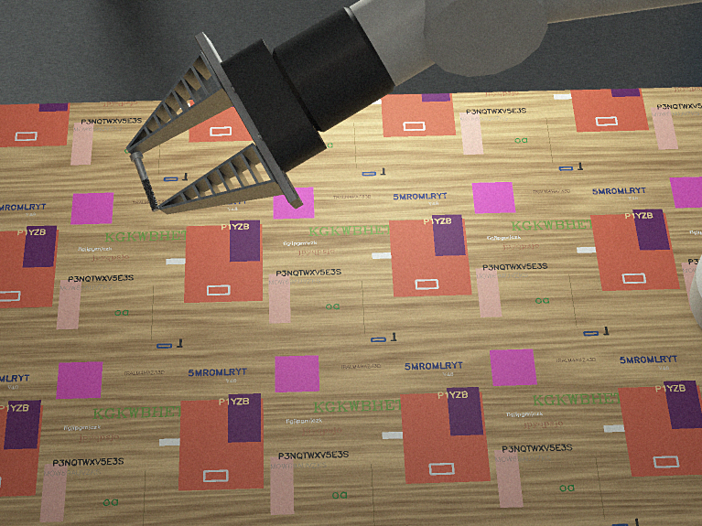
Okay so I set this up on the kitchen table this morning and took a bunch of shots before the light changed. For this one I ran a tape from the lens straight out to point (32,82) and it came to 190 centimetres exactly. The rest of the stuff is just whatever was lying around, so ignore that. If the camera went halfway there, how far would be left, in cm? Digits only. 95
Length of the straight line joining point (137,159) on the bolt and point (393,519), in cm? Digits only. 23.3
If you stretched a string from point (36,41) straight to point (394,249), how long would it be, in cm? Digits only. 114.1
